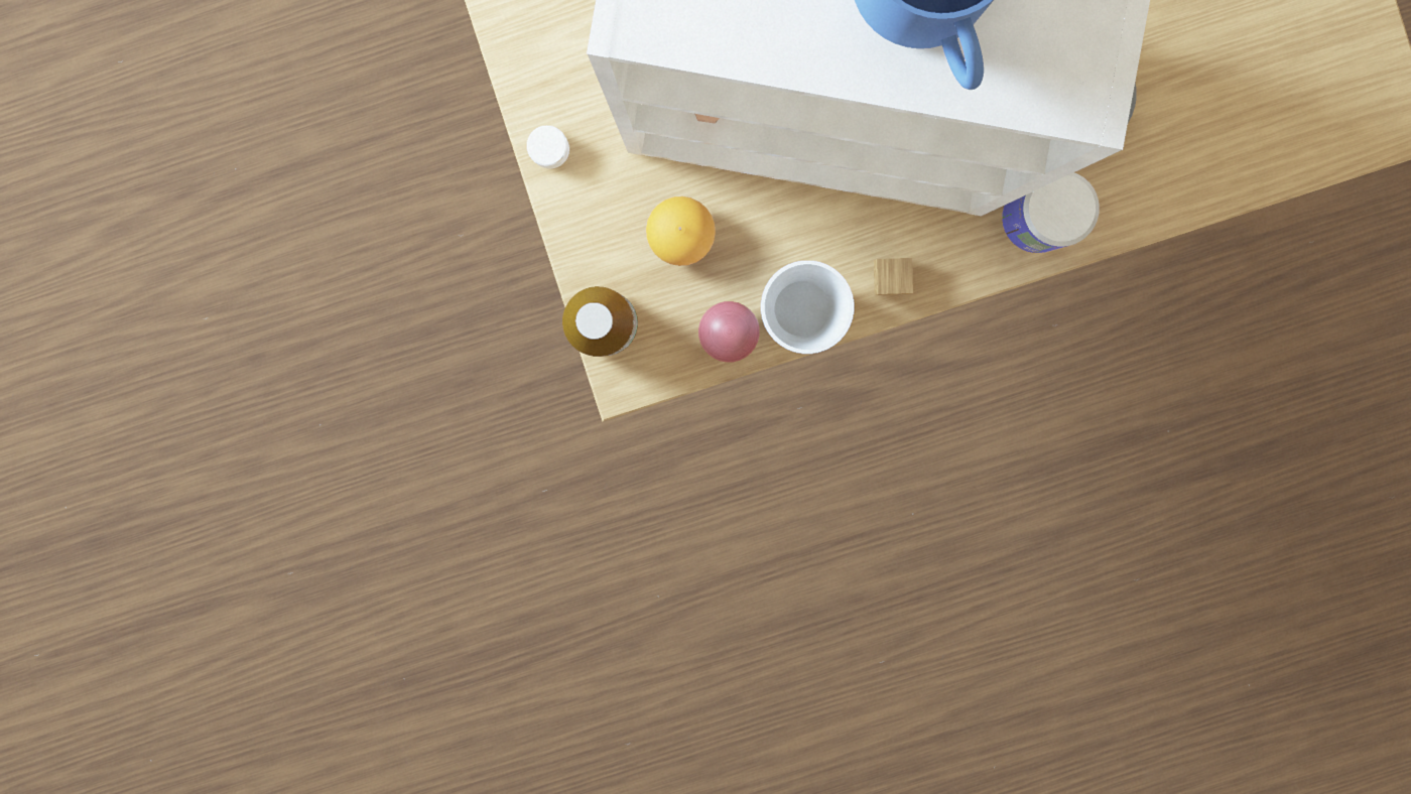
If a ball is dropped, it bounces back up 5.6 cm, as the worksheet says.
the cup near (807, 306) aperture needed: 8.6 cm
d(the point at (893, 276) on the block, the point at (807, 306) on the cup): 8.7 cm
